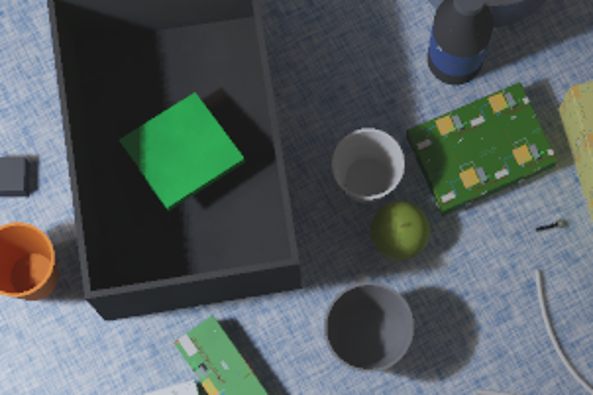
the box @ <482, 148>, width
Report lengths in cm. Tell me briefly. About 9 cm.
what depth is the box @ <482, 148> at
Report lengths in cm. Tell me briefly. Its depth is about 200 cm.
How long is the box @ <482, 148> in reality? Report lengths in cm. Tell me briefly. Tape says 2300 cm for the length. About 13 cm, going by the photo. Is 2300 cm a typo?
